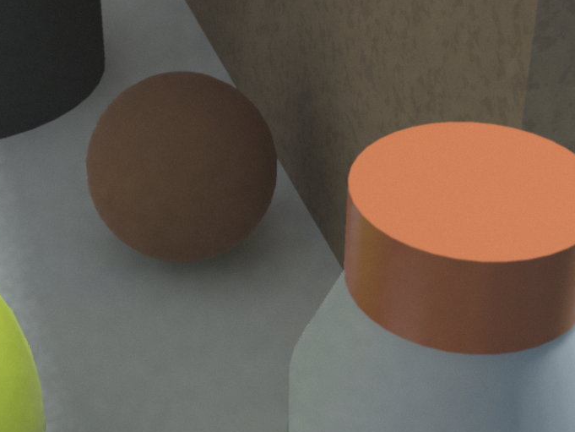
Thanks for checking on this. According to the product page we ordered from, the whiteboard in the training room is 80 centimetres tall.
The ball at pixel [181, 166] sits 27.4 centimetres from the camera.
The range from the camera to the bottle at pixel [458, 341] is 14.8 centimetres.
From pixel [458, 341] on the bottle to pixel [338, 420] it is 2 centimetres.
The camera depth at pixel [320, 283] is 29.6 centimetres.
